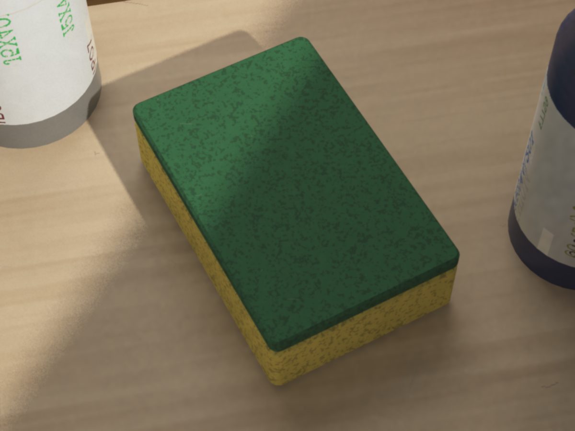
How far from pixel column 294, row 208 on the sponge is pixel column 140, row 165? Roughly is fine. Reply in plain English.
I get 8 centimeters.
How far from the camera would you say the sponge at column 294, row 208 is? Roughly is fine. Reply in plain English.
43 centimeters.
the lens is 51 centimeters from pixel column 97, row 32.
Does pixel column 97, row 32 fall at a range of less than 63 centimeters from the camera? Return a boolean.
true
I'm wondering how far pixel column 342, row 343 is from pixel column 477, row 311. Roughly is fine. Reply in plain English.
5 centimeters
